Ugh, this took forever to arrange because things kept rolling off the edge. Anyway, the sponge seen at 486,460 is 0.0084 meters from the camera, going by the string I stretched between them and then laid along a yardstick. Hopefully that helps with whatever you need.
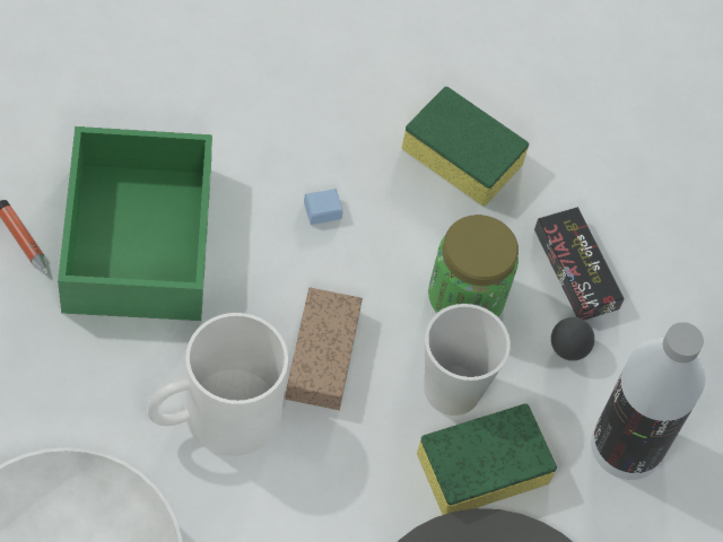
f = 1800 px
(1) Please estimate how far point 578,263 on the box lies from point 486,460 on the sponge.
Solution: 0.23 meters
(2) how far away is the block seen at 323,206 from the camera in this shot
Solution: 1.68 meters
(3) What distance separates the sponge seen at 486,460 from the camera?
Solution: 0.0084 meters can't be right. It looks like about 1.55 meters.
